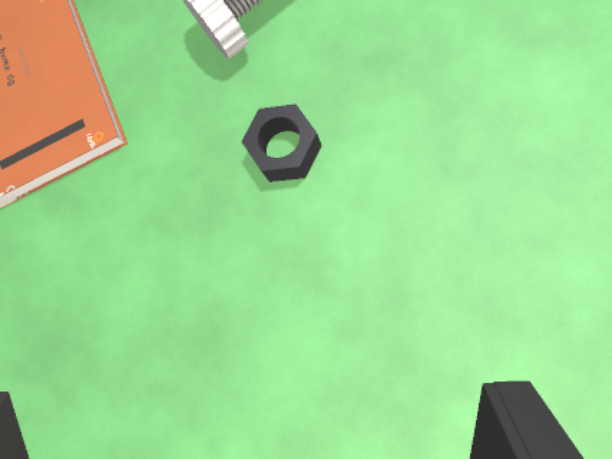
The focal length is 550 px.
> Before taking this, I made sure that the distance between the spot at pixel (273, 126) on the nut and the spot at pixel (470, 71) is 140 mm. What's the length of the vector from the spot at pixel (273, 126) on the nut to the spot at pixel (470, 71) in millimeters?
140 mm.
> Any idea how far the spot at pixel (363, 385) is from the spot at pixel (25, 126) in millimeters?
310 mm.
